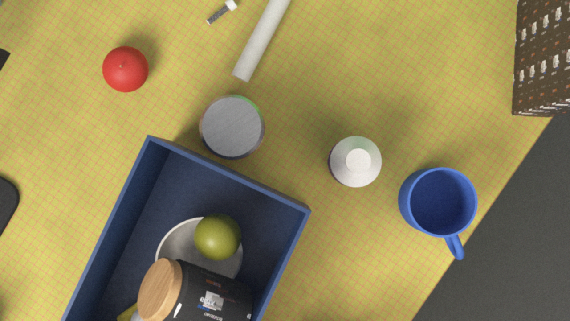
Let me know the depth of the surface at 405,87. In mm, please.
It's roughly 1291 millimetres from the lens.

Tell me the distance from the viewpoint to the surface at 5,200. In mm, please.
The camera is 1282 millimetres from the surface at 5,200.

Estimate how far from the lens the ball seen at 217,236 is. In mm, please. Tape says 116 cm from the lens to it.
1160 millimetres.

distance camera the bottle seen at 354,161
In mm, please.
It's 1149 millimetres away.

